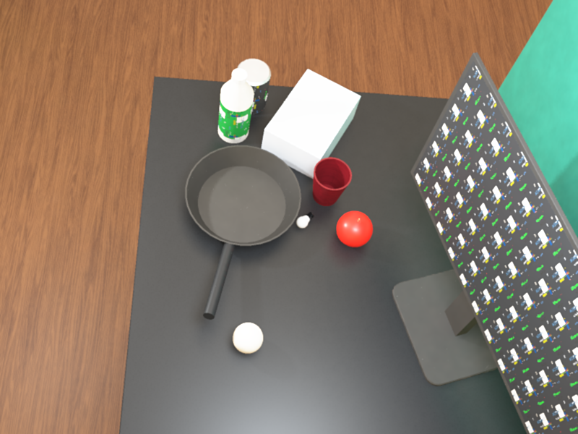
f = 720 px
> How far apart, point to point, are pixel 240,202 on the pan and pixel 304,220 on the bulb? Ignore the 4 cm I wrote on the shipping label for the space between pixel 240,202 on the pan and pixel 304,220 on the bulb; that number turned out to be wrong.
14 cm
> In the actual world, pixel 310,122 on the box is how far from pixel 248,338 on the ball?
49 cm
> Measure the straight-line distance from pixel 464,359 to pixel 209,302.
51 cm
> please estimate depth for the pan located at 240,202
152 cm
